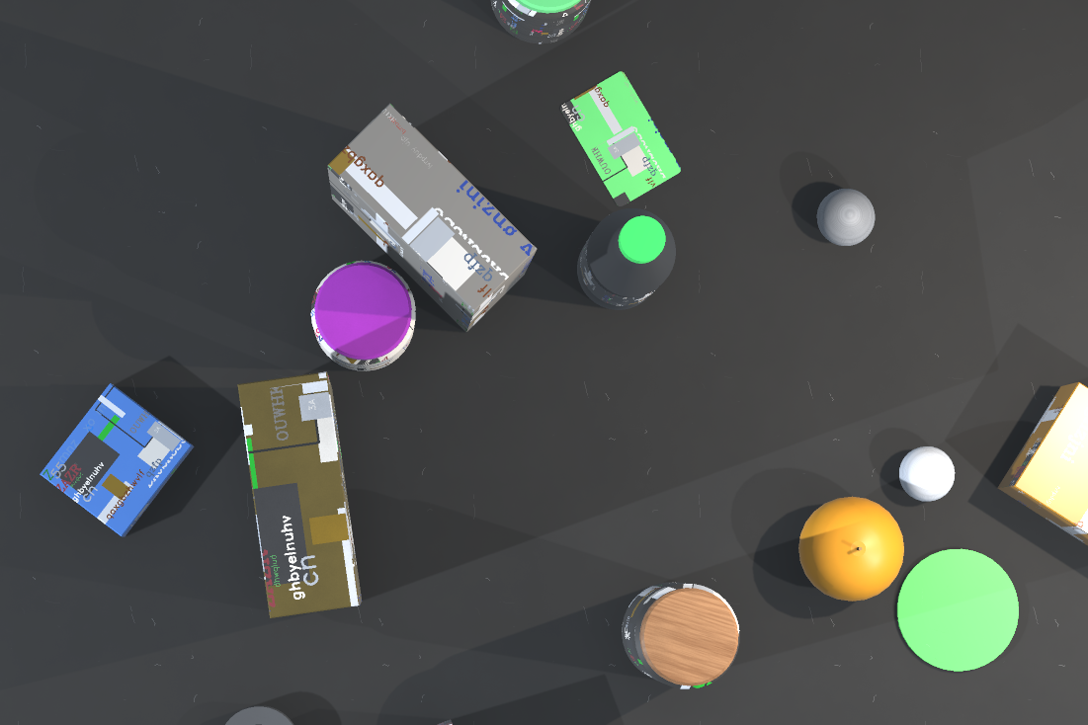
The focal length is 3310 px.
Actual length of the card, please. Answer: 0.09 metres.
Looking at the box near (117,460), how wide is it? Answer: 0.07 metres.
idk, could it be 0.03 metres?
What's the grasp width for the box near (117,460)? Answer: 0.07 metres.
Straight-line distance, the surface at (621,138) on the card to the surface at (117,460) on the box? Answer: 0.43 metres.
